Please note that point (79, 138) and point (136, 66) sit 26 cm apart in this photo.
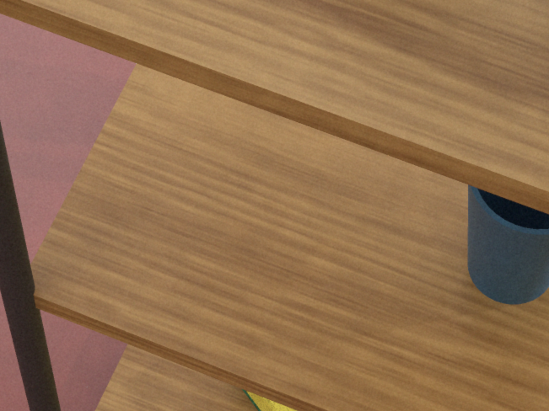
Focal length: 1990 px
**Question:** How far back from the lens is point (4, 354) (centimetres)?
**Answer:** 104.1 cm.

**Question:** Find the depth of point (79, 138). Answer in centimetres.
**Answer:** 110.2 cm.

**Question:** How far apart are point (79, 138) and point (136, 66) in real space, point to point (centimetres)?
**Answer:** 26 cm.

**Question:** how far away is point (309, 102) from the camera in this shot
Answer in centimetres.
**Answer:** 58.1 cm.

